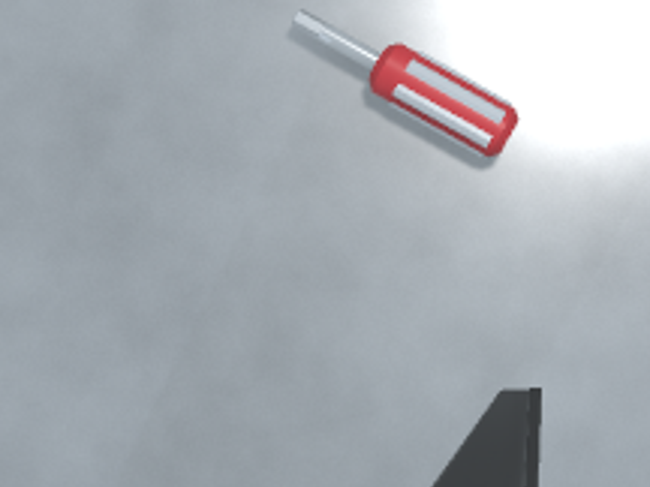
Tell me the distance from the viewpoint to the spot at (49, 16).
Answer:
407 millimetres.
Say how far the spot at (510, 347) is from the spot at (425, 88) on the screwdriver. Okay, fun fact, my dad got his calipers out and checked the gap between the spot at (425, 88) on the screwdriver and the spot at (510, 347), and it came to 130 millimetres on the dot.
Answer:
130 millimetres.
